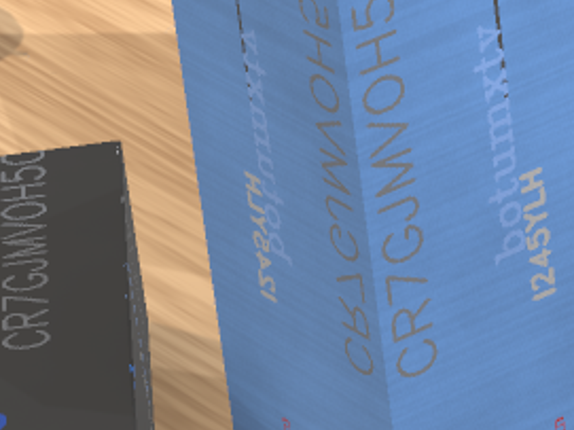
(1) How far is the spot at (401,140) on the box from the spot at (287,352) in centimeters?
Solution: 8
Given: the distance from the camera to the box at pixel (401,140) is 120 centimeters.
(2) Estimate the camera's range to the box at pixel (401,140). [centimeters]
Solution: 120
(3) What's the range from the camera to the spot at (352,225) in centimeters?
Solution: 121
